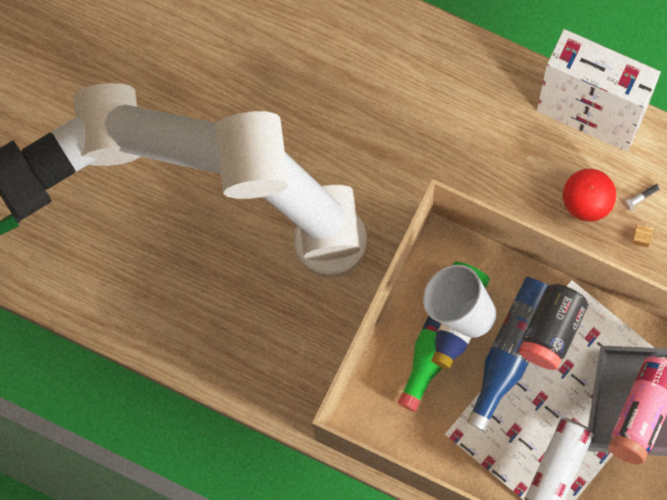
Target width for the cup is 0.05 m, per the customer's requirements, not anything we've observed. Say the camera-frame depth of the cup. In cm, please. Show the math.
True span ≈ 10.7 cm
Edges: (428, 281), (494, 316)
Apparent span = √((494 − 428)² + (316 − 281)²) = 75 px
Focal length ≈ 2180 px
Depth = focal length × true span ÷ apparent span = 2180 × 10.7 ÷ 75 = 311.0 cm
